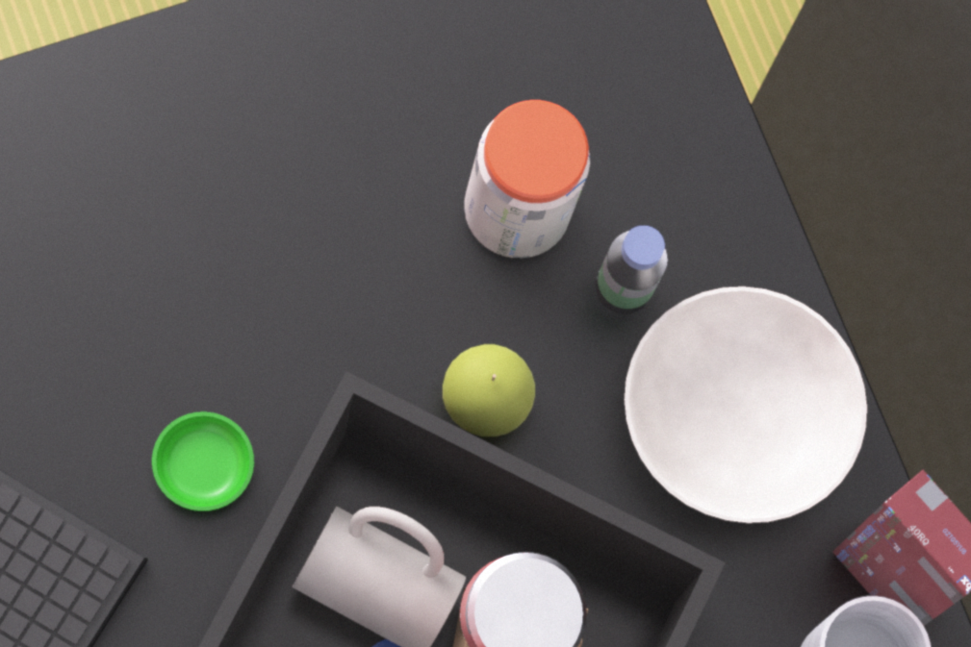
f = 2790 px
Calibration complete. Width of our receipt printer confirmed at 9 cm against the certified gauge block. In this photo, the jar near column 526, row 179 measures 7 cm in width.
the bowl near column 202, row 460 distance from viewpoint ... 182 cm
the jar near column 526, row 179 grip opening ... 7 cm
